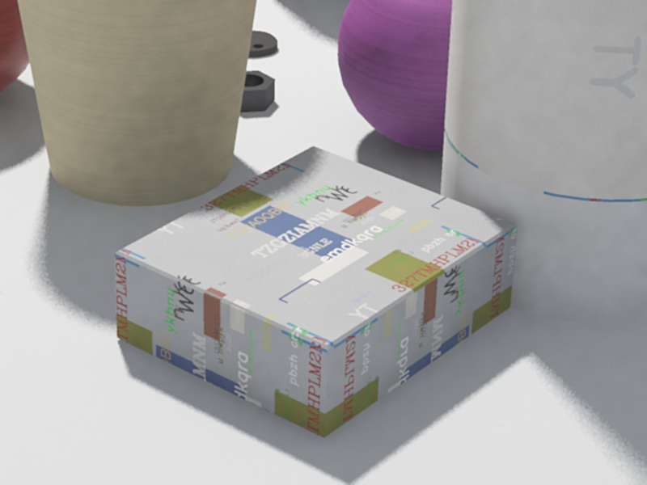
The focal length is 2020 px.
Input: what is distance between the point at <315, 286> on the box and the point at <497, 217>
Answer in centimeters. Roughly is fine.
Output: My estimate is 7 centimetres.
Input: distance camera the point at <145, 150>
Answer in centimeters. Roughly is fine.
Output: Around 63 centimetres.
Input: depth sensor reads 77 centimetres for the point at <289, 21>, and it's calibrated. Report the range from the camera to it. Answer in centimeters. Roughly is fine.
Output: Using the given value, 77 centimetres.
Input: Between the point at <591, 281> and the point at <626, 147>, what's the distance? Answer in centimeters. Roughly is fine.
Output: 4 centimetres
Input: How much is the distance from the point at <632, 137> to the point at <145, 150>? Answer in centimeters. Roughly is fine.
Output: Straight line: 16 centimetres.
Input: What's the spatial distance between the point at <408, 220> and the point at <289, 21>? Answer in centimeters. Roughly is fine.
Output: I get 21 centimetres.
